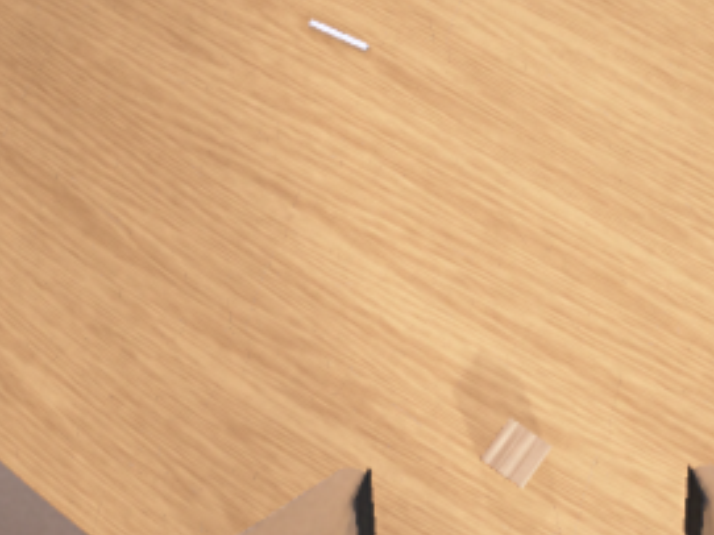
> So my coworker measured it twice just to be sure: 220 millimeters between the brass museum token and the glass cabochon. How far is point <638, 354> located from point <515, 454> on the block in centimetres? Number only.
8.7
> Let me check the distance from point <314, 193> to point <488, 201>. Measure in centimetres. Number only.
9.3
